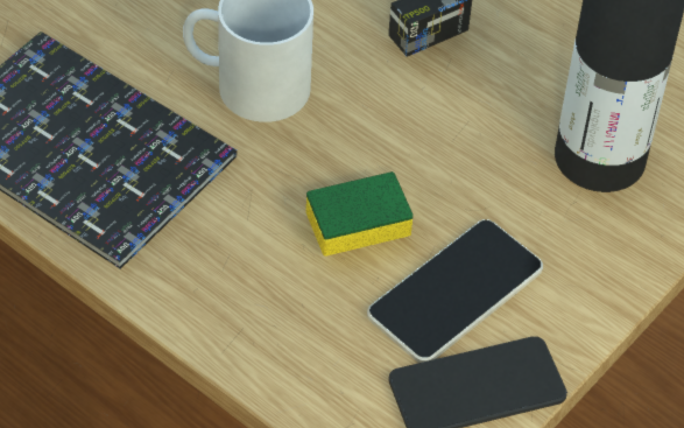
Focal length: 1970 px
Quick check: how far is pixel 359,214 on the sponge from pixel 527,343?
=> 0.6 feet or so.
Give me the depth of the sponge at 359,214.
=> Approximately 5.9 feet.
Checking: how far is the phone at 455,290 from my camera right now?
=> Close to 5.8 feet.
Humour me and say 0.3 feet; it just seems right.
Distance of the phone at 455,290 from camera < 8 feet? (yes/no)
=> yes
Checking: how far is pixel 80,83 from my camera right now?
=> The depth is 6.3 feet.
